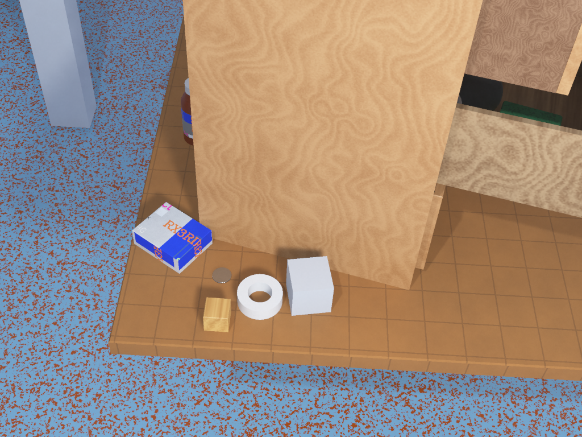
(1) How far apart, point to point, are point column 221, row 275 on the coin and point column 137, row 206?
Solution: 1259 mm
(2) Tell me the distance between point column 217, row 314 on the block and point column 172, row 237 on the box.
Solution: 142 mm
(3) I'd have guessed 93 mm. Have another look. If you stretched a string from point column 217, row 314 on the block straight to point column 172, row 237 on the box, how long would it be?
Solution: 142 mm
